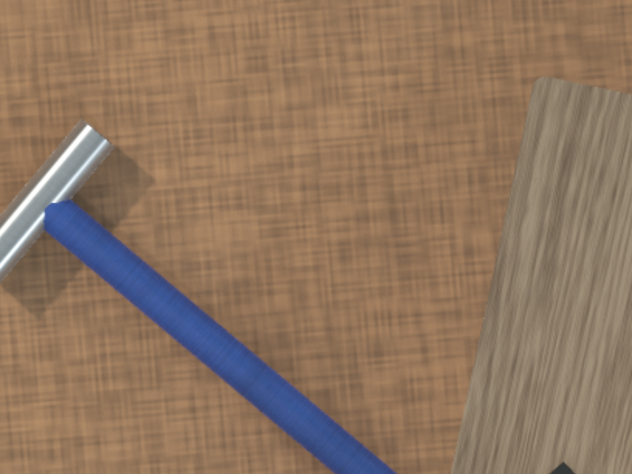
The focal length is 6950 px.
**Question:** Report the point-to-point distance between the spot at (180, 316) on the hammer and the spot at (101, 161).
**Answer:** 0.4 feet

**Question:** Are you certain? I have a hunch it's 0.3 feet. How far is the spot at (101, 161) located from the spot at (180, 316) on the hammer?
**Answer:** 0.4 feet

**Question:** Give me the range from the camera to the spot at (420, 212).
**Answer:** 14.1 feet

